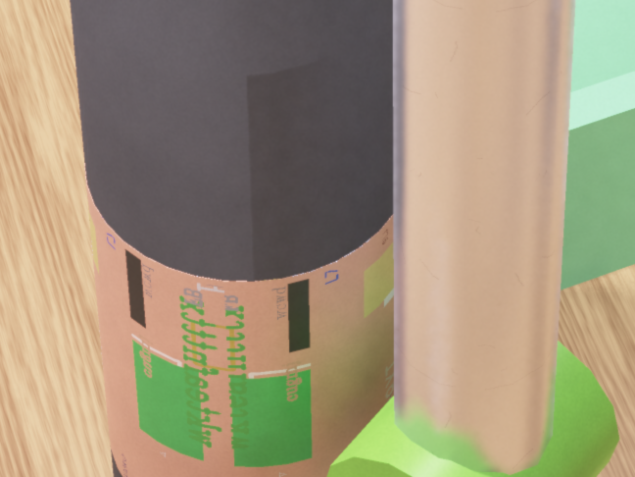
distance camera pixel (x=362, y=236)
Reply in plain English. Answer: The z-distance from the camera to pixel (x=362, y=236) is 89.2 centimetres.
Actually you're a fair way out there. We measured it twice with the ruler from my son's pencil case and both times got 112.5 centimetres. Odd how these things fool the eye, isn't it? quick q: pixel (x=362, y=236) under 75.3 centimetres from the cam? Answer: no
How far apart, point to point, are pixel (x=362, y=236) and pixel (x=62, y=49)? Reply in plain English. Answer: Between pixel (x=362, y=236) and pixel (x=62, y=49), the distance is 36.9 centimetres.
